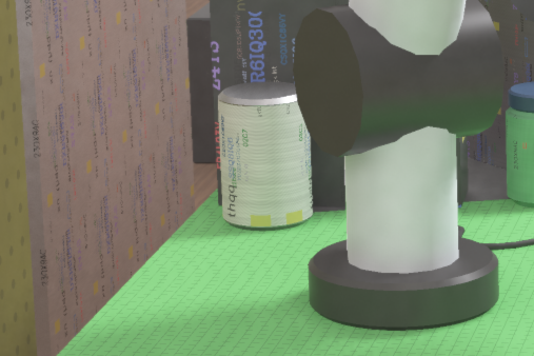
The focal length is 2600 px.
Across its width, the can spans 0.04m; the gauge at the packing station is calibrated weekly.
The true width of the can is 0.04m.
